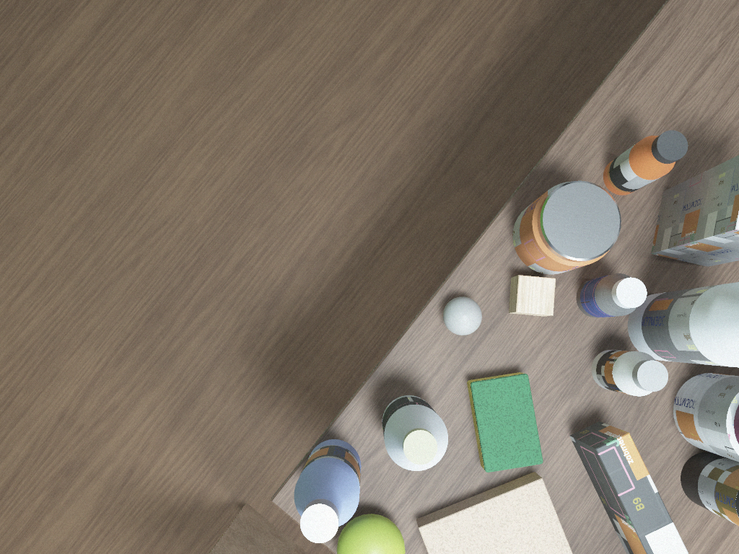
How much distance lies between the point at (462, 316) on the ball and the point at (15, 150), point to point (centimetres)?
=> 118.1 cm
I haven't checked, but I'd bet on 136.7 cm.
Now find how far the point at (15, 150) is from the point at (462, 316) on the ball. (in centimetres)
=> 118.1 cm
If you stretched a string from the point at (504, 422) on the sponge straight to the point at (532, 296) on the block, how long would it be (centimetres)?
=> 13.9 cm
